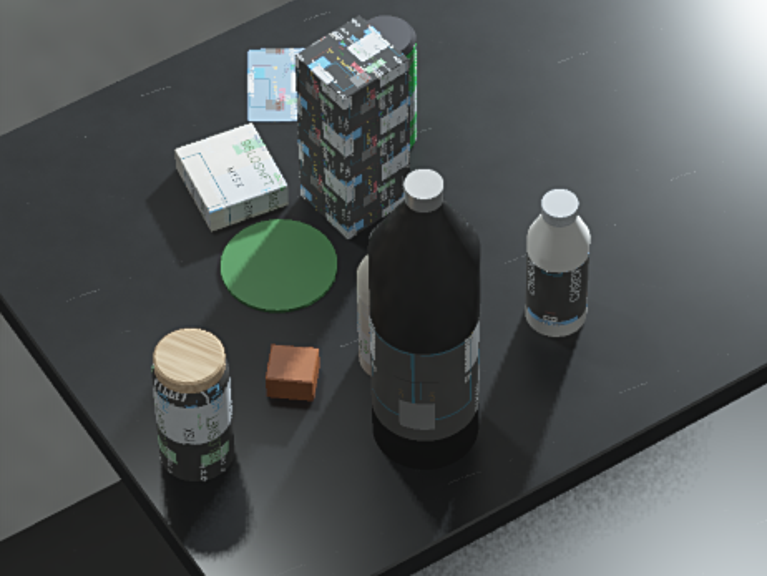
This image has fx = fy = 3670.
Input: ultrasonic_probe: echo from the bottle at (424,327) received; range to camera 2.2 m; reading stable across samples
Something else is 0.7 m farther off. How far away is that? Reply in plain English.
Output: Going by the figure you gave, it's 2.9 m.
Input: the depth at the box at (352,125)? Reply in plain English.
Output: The box at (352,125) sits 2.3 m from the camera.
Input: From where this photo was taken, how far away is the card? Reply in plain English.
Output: The distance between the lens and the card is 2.5 m.
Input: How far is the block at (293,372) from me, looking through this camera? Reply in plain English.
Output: The block at (293,372) has a depth from the camera of 2.3 m.
